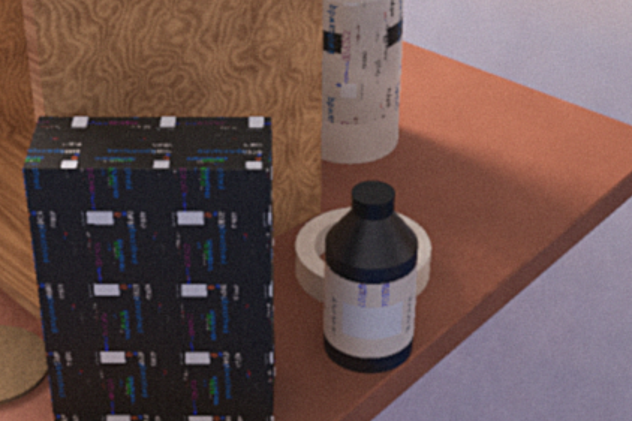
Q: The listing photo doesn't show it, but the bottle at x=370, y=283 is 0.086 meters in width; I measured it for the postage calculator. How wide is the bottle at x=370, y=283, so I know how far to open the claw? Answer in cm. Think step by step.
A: Real span ≈ 8.6 cm (as stated)
Answer: 8.6 cm
